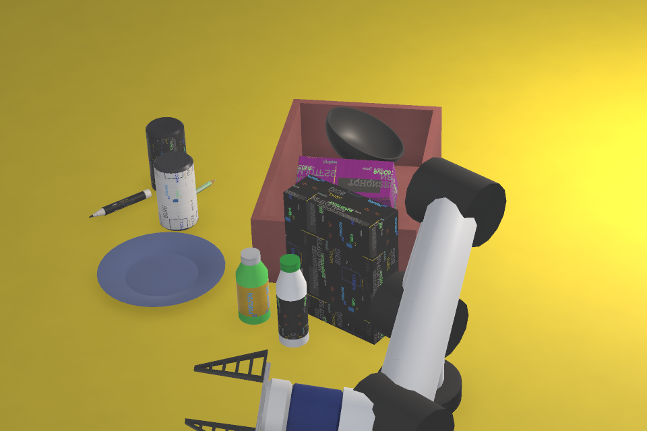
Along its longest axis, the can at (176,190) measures 0.13 meters.
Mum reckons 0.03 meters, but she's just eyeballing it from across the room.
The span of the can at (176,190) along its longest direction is 0.13 meters.
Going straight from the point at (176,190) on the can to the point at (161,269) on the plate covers 0.14 meters.
